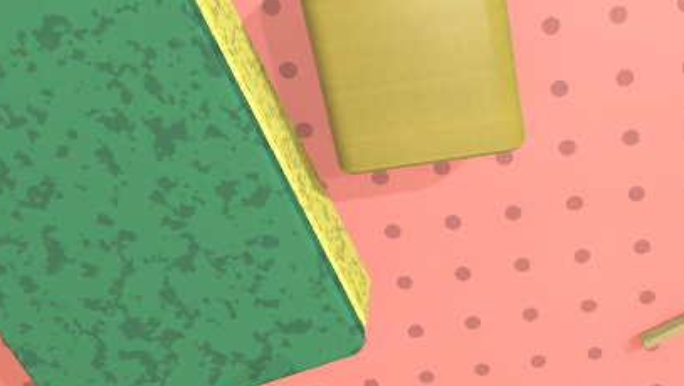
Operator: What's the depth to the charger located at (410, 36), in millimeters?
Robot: 209 mm
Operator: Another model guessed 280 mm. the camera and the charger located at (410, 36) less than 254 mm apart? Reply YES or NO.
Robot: YES
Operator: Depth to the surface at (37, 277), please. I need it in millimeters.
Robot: 228 mm
